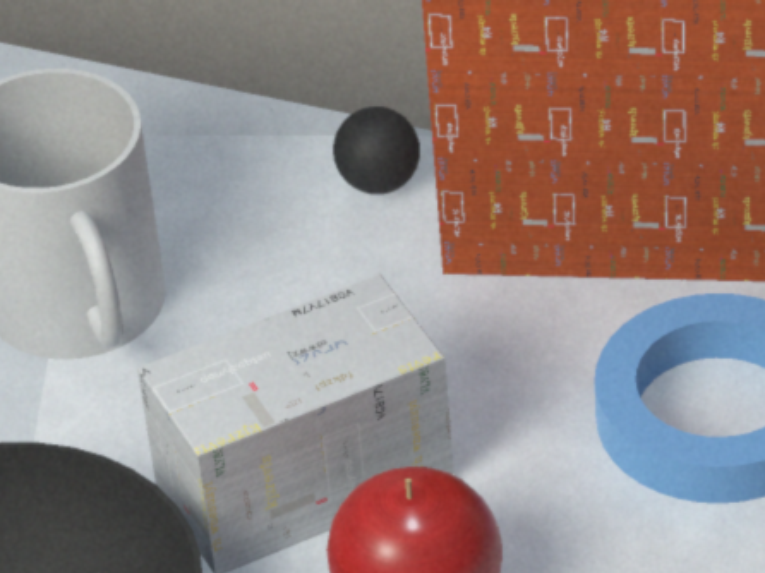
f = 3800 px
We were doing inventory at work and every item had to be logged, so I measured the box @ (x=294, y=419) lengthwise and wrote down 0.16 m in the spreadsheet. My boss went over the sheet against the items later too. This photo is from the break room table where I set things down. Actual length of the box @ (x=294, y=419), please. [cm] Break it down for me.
Physical span ≈ 16.0 cm (from the question)
Answer: 16.0 cm
